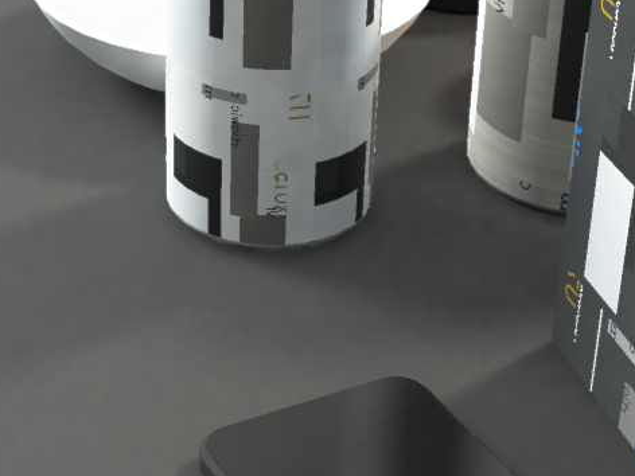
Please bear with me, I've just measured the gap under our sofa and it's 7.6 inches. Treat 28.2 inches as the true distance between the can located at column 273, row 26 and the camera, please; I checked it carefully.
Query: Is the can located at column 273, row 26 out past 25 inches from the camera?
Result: Yes
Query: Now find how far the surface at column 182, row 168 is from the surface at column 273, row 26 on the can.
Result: Straight line: 3.5 inches.
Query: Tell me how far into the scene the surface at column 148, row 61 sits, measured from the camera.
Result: The depth is 32.8 inches.
